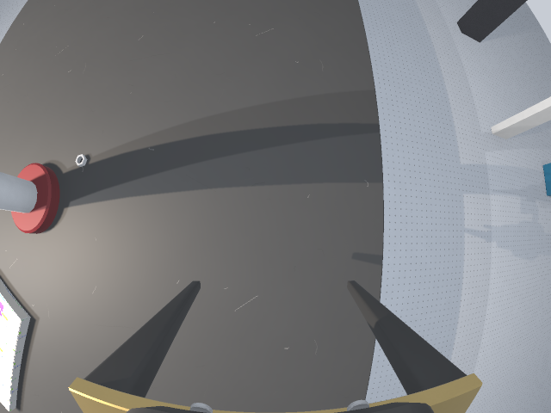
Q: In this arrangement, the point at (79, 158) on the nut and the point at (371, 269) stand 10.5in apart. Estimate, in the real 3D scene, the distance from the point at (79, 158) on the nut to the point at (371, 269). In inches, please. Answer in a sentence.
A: The stated value is 10.5in.
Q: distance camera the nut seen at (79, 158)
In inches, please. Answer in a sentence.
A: It's 7in away.
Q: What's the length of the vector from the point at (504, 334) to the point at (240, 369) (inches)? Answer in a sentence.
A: I get 48.2in.
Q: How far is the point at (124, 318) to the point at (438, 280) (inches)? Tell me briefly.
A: Straight line: 33.3in.
